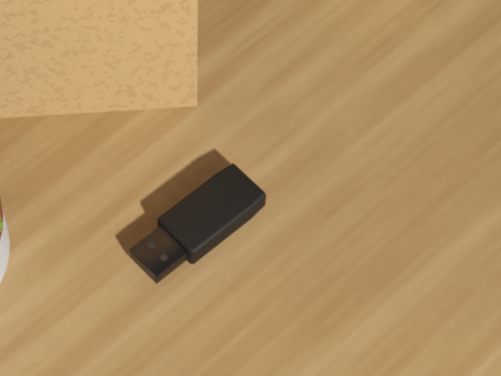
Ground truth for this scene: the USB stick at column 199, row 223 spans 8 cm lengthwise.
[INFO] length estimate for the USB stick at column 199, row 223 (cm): 8
